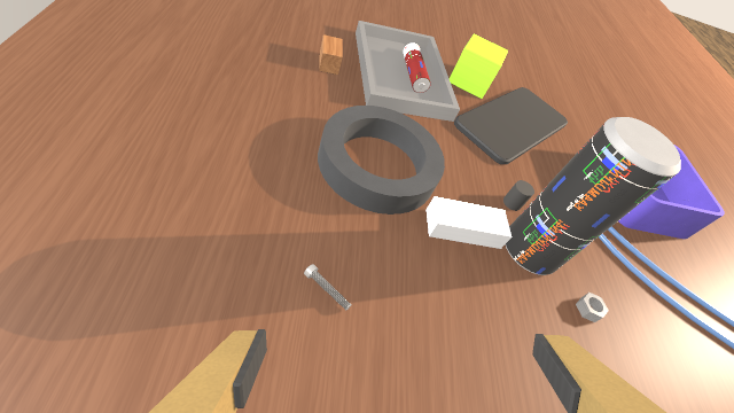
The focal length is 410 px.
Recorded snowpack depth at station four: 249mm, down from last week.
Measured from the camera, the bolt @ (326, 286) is 278mm away.
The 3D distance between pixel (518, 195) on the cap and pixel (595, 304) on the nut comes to 110mm.
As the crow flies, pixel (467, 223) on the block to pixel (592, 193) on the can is 95mm.
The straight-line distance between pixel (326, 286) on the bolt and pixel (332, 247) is 38mm.
